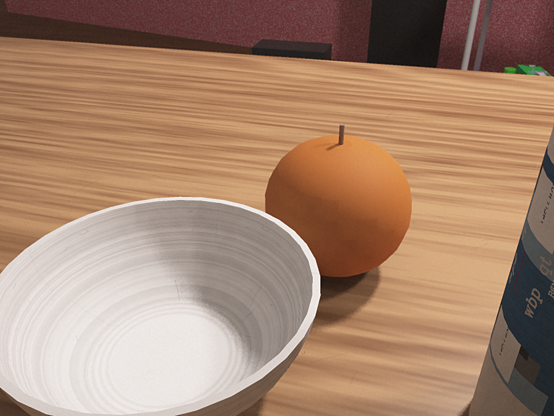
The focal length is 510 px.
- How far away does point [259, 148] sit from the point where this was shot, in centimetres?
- Approx. 41.5cm
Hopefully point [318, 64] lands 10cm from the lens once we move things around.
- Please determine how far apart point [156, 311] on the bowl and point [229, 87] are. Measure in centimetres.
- Approx. 34.5cm
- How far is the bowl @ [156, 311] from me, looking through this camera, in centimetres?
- Approx. 24.8cm
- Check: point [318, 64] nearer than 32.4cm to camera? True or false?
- False
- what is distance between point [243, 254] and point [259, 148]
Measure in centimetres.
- Approx. 17.9cm
